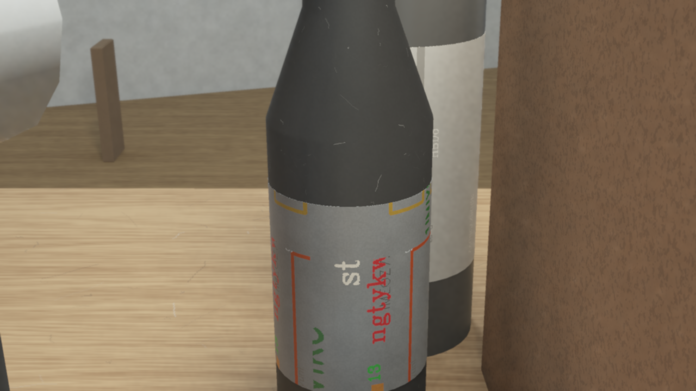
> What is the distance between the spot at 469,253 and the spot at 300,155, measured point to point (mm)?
about 153 millimetres
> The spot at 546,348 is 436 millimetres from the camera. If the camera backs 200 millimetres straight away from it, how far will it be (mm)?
636 millimetres
